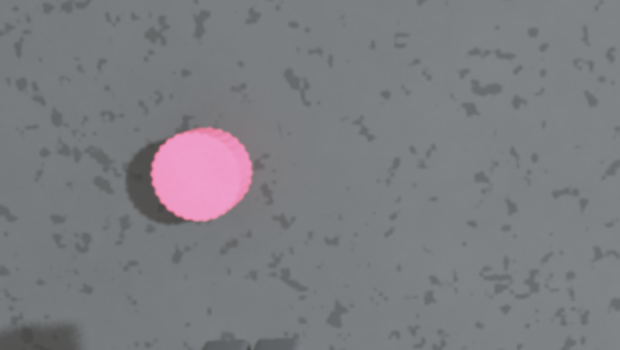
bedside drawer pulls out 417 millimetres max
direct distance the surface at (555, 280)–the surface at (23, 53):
187 millimetres
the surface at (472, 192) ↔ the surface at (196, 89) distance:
95 millimetres
